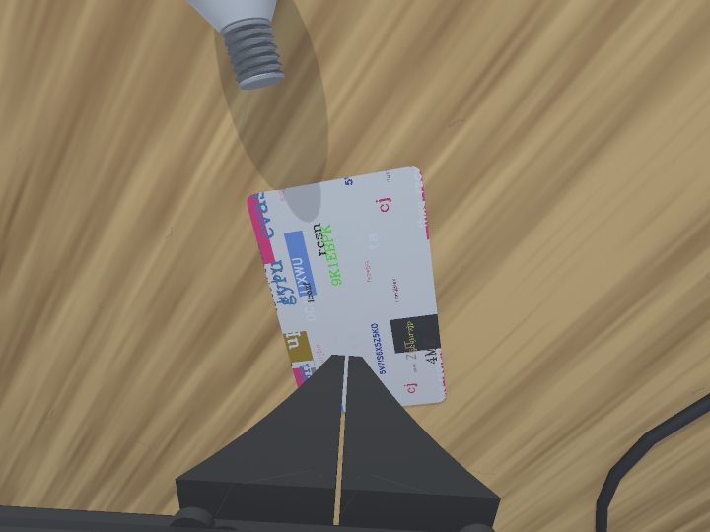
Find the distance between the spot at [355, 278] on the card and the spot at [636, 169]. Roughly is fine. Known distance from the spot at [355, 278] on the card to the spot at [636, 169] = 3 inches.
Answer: 3 inches
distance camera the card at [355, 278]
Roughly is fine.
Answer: 4 inches
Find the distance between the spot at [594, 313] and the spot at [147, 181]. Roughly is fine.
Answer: 5 inches
